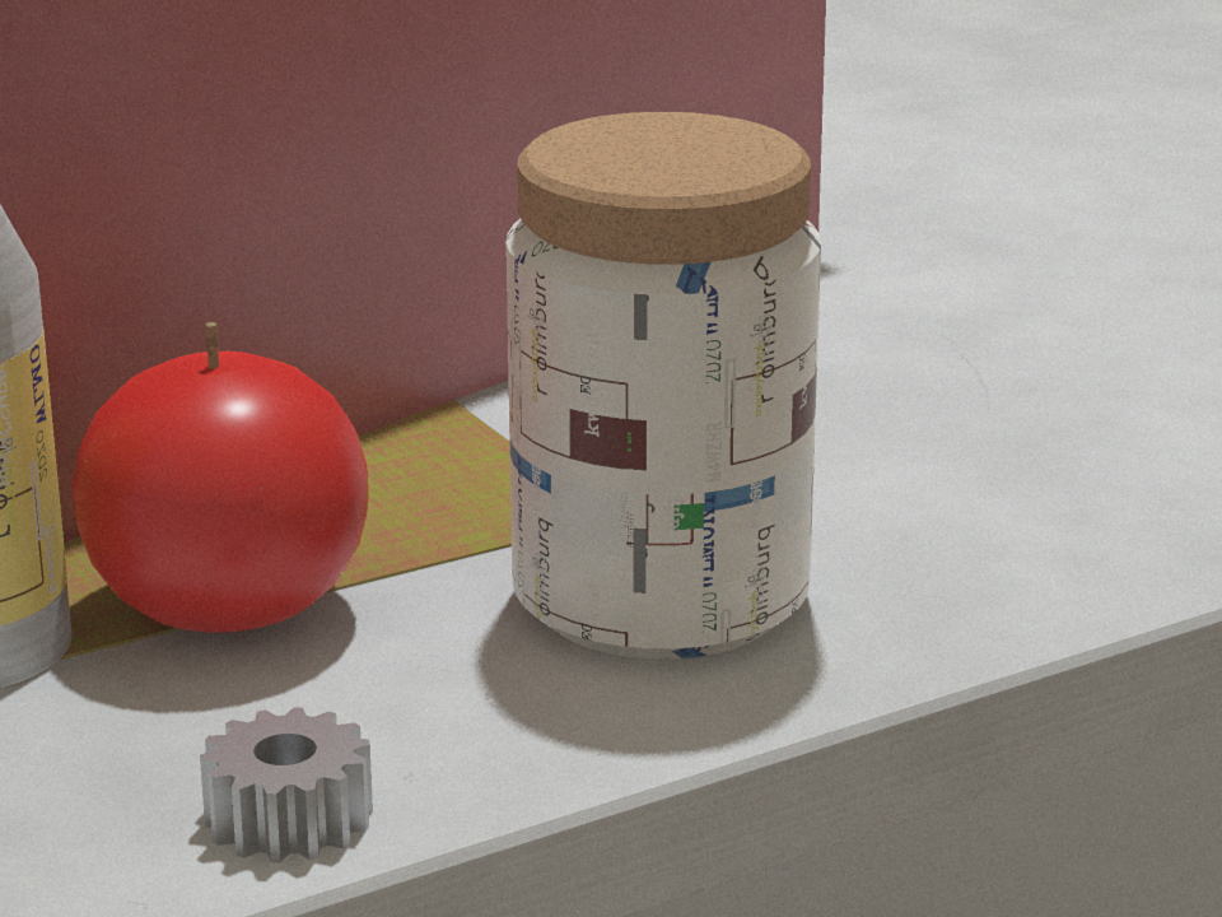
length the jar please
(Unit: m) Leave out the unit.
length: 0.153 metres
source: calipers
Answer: 0.153
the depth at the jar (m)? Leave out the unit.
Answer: 0.711
